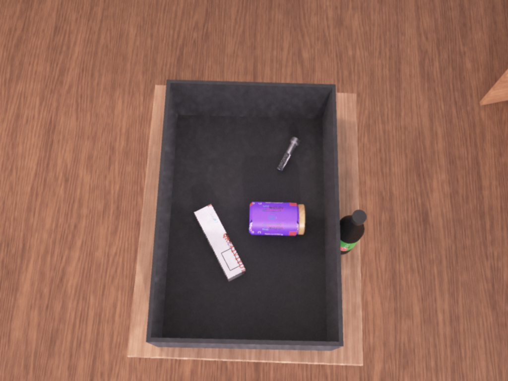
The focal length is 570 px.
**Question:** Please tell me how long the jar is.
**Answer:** 0.13 meters.

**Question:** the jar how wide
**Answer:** 0.08 meters.

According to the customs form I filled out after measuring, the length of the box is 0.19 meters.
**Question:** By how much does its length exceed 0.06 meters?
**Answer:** 0.13 meters.

